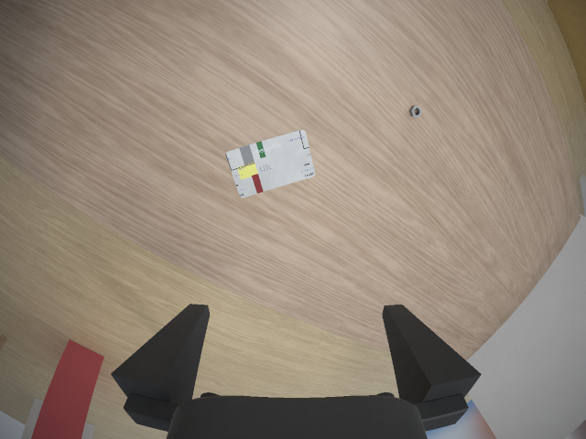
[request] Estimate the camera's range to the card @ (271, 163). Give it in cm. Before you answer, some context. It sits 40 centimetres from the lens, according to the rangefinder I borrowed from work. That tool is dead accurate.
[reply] 40 centimetres
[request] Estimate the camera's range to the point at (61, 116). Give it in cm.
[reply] 30 centimetres
